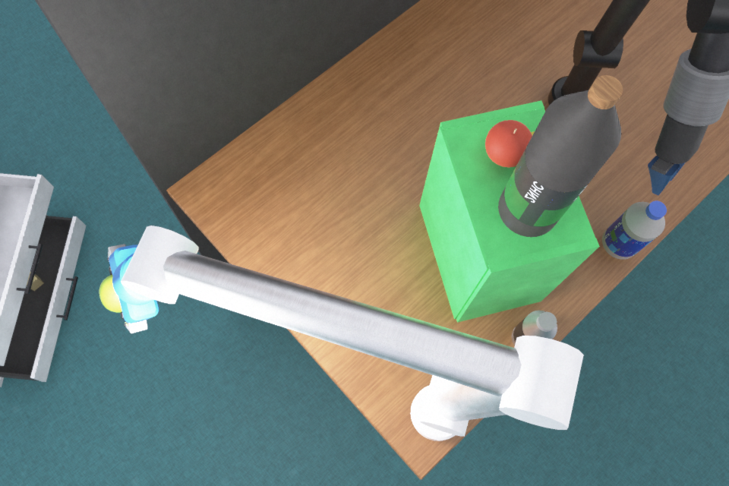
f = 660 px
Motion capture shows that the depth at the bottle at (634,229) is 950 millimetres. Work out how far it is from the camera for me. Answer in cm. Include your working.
Depth ≈ 95.0 cm (your figure)
So the depth is 95.0 cm.
